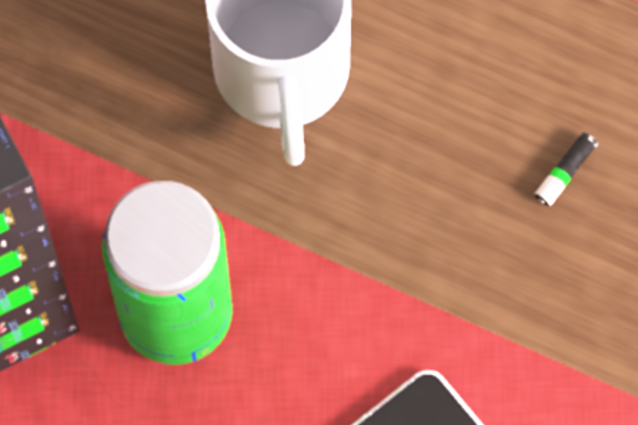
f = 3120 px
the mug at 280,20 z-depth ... 1.7 m
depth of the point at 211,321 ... 1.6 m
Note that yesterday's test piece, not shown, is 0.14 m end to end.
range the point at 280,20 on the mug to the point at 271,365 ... 0.2 m
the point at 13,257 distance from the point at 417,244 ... 0.3 m
